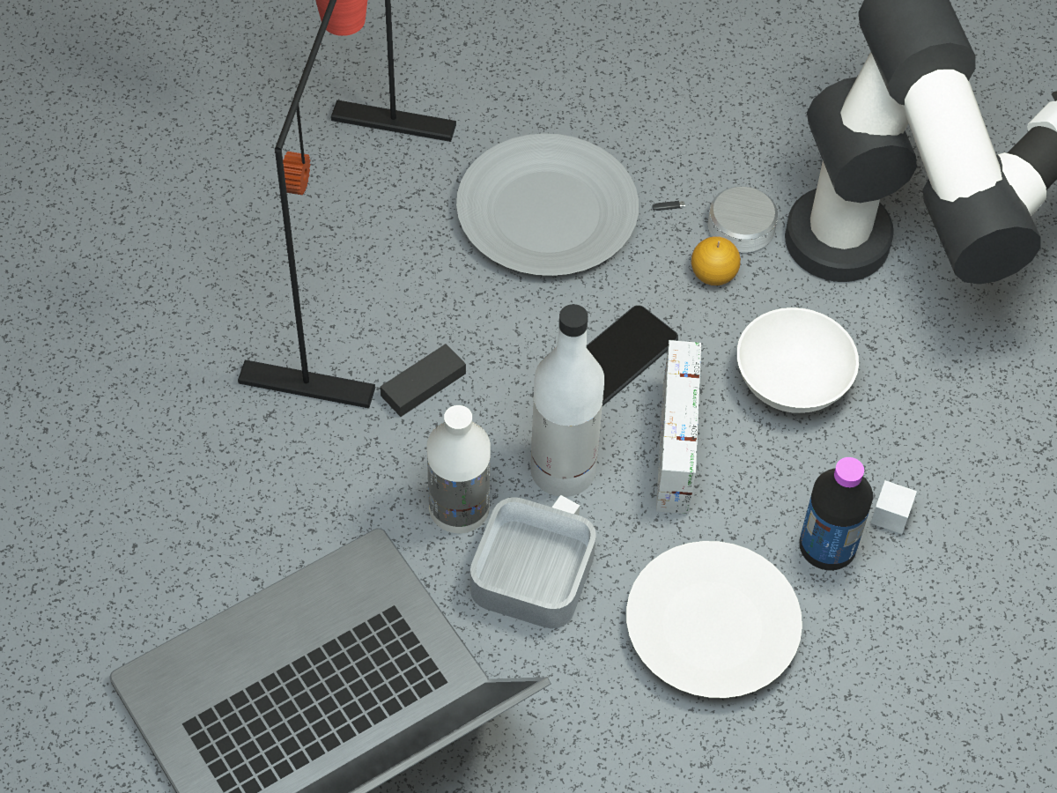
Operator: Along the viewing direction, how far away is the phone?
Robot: approx. 2.45 meters
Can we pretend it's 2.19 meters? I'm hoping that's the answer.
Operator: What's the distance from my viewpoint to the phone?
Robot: approx. 2.45 meters
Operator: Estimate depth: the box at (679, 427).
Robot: approx. 2.29 meters
